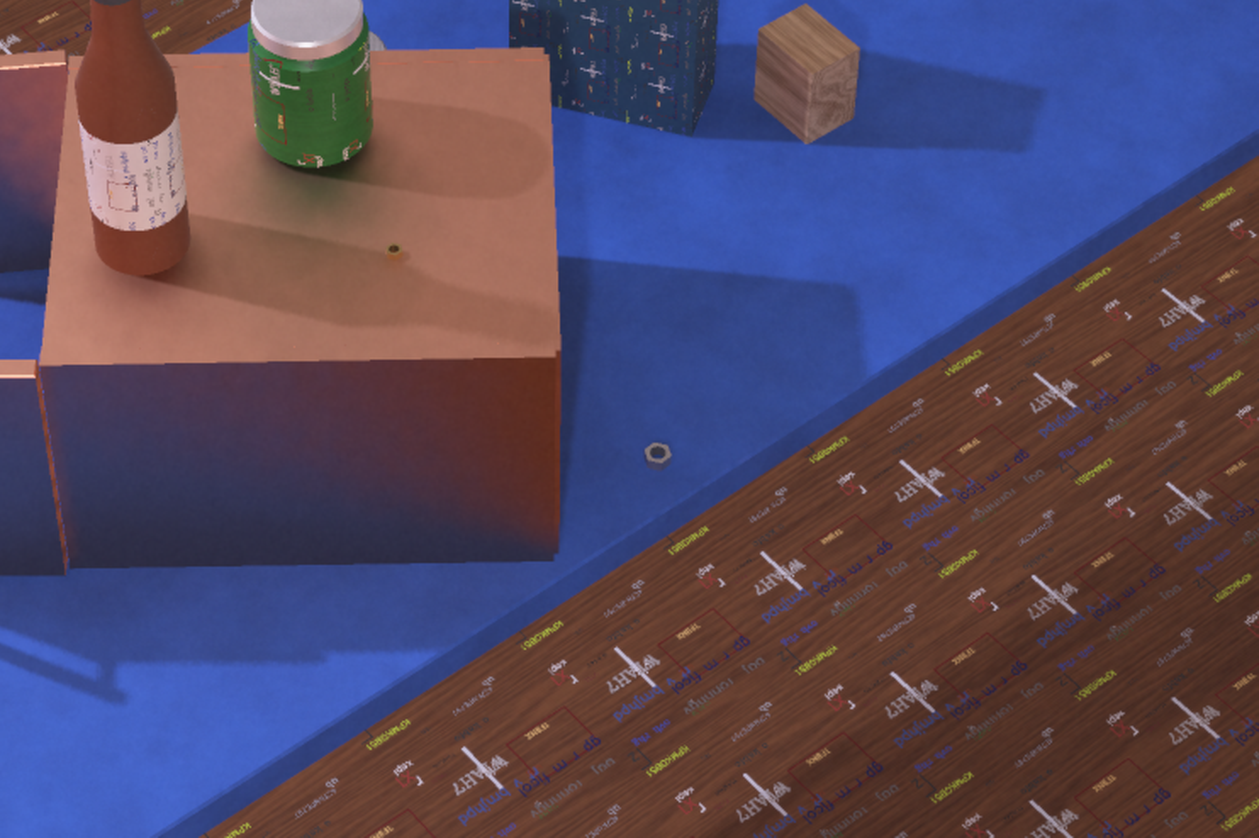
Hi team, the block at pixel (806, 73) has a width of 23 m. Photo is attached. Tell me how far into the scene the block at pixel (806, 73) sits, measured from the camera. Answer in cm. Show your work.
23 m can't be right, so I'll go by the picture.
True size ≈ 9.2 cm
Edge pixels: (758, 32), (853, 113)
Size in the image = √((853 − 758)² + (113 − 32)²) = 125 px
Focal length ≈ 3530 px
Depth = focal length × true size / size in the image = 3530 × 9.2 / 125 = 259.8 cm
